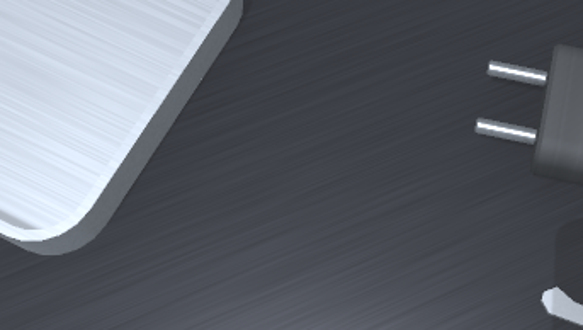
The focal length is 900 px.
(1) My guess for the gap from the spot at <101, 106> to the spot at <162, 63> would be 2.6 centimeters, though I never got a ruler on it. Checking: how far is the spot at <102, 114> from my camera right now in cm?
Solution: 27.6
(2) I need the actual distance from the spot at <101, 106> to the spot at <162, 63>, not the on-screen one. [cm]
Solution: 2.1
